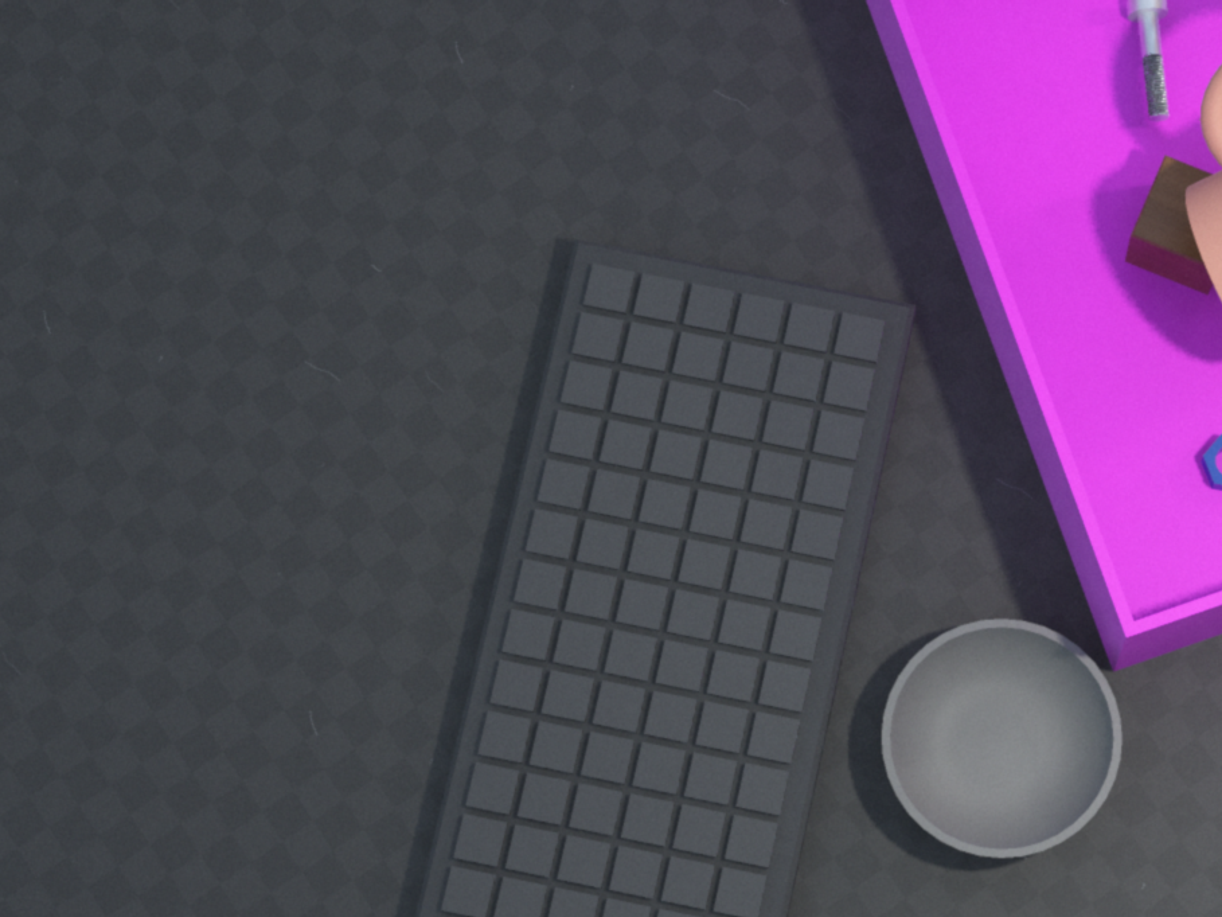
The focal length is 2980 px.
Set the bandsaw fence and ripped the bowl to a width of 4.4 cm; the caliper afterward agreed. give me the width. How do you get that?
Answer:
Physical size = 4.4 cm (your figure)
No estimate is needed, so the answer is 4.4 cm.
